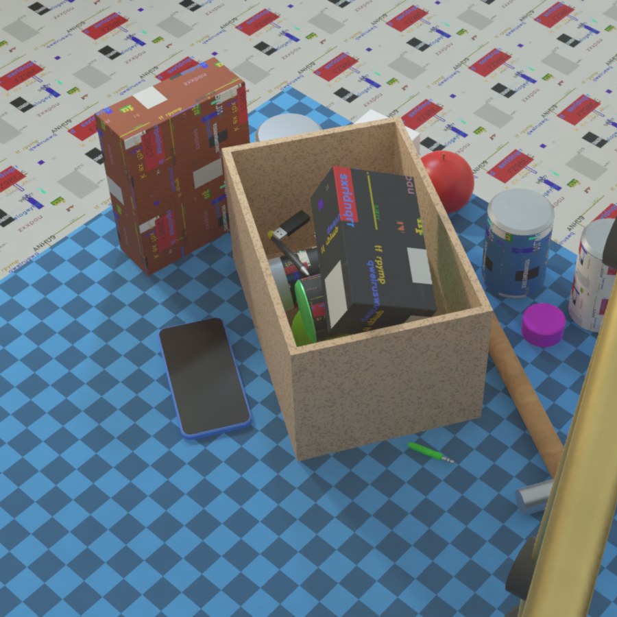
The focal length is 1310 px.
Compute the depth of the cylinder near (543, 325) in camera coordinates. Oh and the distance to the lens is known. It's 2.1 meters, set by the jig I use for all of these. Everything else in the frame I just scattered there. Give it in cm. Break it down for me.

Distance from the camera ≈ 210.0 cm (your figure)
Answer: 210.0 cm
